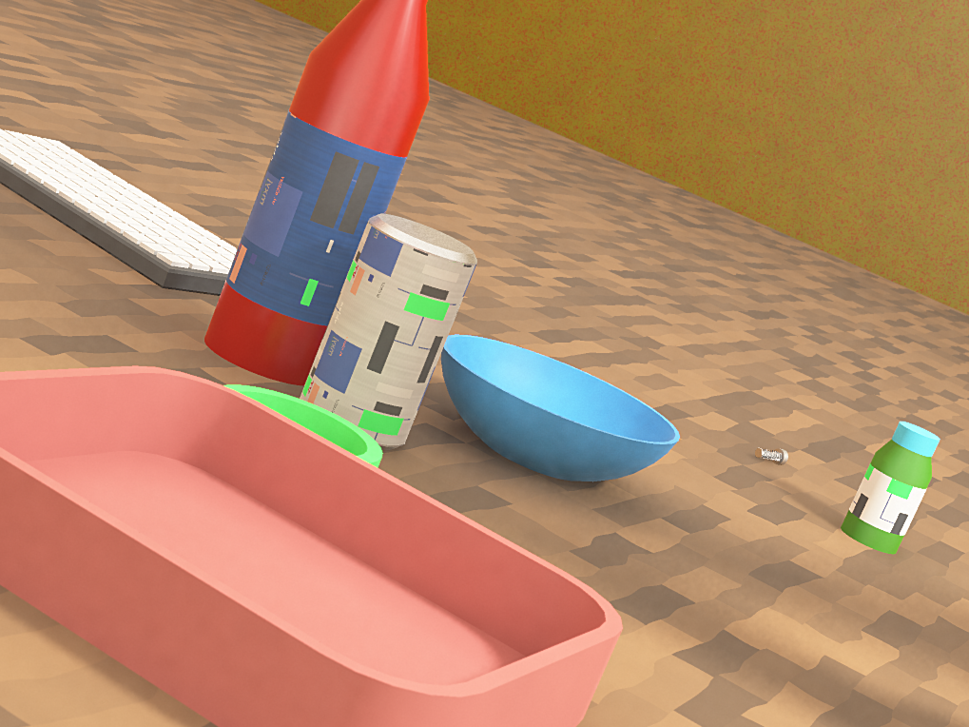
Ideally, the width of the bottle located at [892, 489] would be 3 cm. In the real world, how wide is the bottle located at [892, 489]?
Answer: about 4.2 cm
